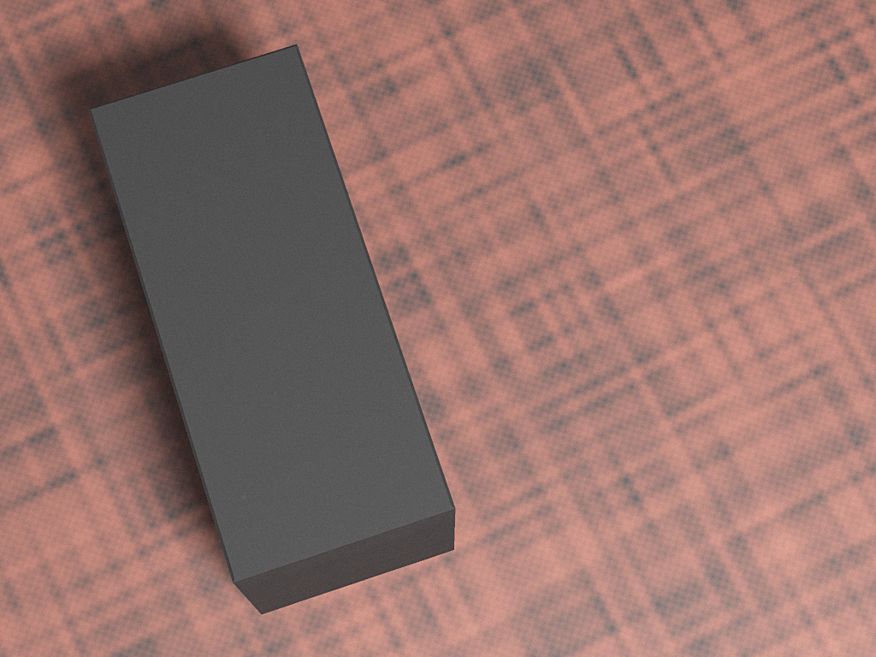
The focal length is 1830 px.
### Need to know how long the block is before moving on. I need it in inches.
About 4.1in.

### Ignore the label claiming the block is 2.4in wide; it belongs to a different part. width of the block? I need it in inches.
About 1.6in.

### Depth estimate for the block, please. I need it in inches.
About 13.2in.

